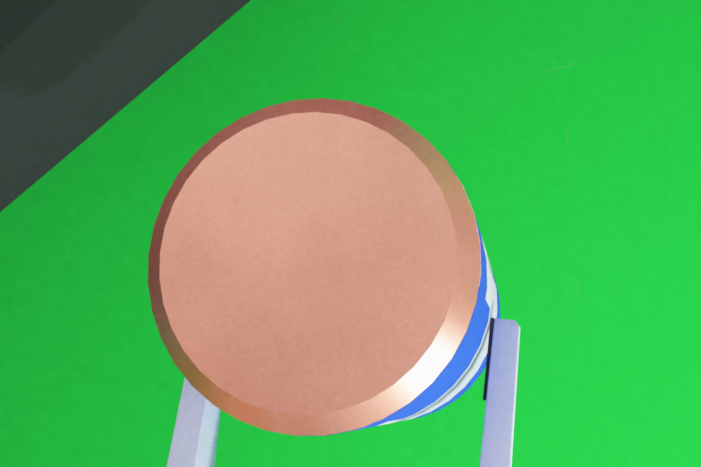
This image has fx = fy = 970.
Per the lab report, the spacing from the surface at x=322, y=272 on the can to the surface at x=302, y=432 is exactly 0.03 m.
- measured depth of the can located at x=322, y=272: 0.181 m
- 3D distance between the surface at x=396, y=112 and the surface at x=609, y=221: 0.117 m
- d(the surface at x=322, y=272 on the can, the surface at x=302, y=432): 0.03 m
